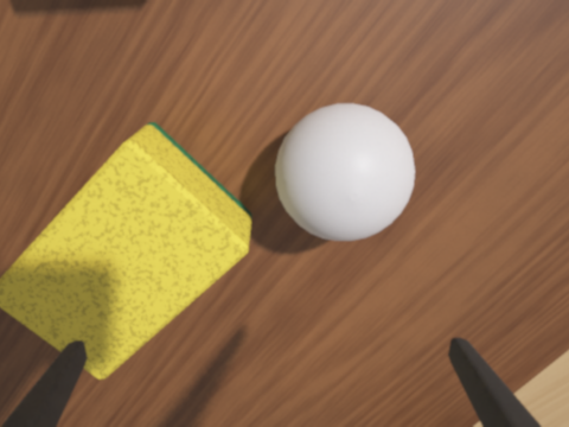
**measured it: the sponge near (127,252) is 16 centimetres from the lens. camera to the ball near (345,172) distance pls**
13.9 centimetres

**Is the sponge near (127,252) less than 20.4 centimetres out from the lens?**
yes

